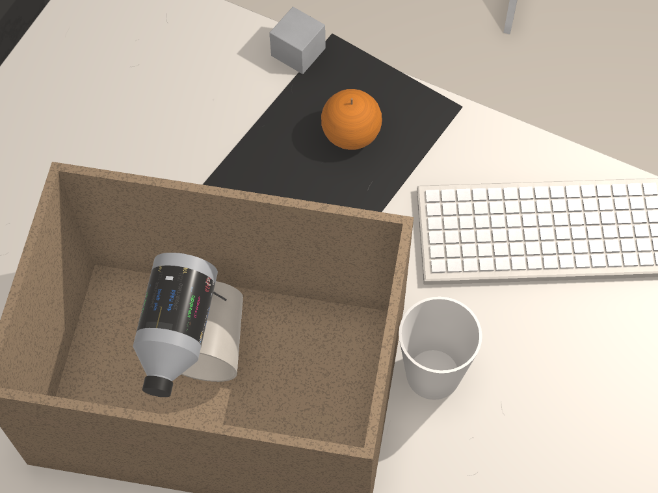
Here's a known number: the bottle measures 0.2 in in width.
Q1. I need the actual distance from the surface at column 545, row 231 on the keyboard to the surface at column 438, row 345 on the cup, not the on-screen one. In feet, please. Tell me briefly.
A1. roughly 0.7ft

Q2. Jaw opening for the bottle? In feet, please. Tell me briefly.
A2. 0.2 in can't be right. It looks like about 0.2ft.

